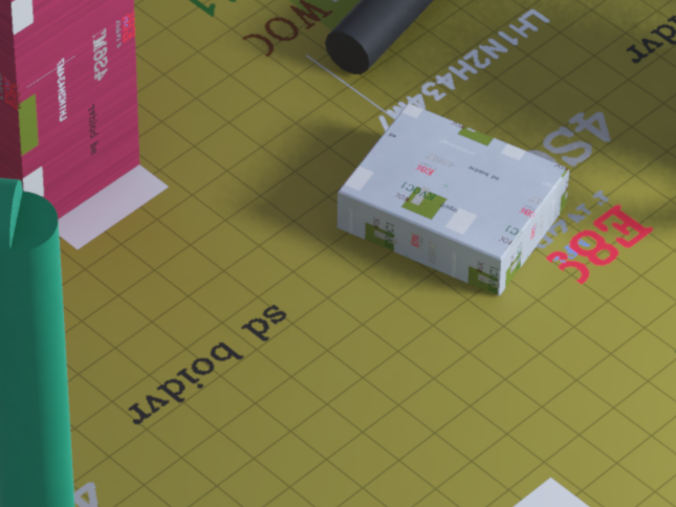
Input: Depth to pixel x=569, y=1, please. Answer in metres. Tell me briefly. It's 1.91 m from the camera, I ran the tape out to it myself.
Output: 1.91 m, going by the figure you gave.
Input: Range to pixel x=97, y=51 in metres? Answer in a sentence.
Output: That's 1.76 m.
